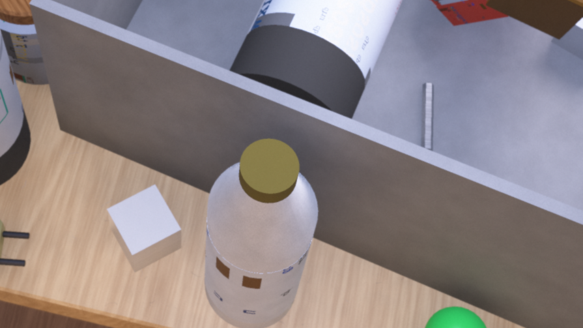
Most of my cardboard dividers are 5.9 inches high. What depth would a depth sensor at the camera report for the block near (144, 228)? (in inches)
approximately 27.5 inches
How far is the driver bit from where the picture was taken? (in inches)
approximately 30 inches
